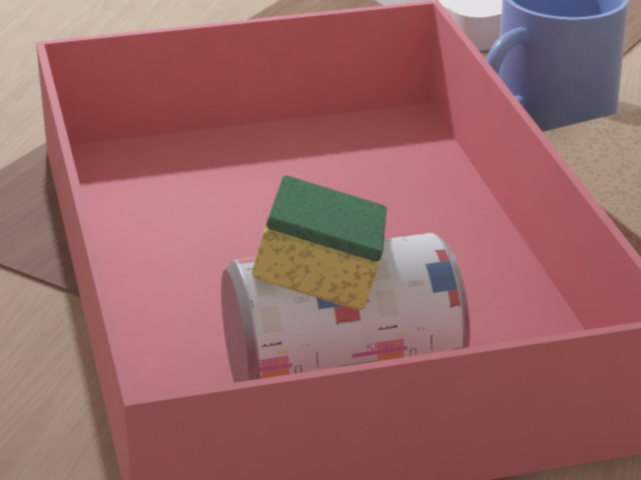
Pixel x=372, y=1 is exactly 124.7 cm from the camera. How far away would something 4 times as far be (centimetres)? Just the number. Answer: 498.8
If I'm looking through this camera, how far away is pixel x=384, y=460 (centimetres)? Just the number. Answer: 74.5
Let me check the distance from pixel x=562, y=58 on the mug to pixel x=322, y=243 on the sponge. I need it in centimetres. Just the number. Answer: 32.4
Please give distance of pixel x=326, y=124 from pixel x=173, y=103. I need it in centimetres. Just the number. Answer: 10.1
